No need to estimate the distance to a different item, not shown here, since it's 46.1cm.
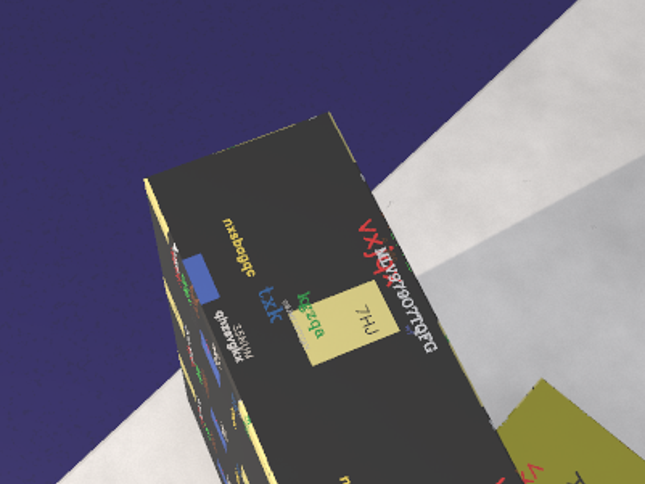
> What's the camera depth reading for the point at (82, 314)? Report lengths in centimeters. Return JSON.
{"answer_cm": 121}
